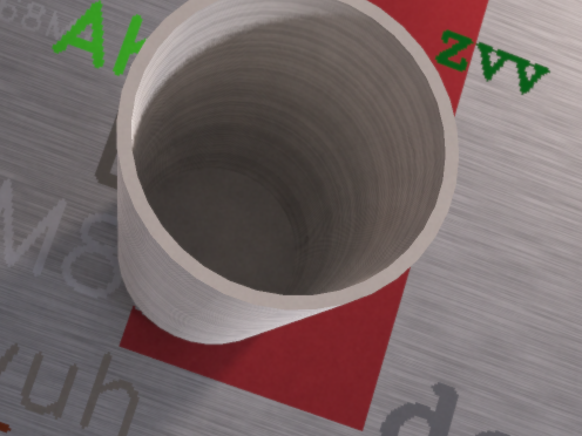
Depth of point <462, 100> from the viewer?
Relative to the camera, point <462, 100> sits at a depth of 44.9 centimetres.
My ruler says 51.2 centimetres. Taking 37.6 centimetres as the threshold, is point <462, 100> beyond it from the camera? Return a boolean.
true
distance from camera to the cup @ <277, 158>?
The distance between the lens and the cup @ <277, 158> is 46.5 centimetres.
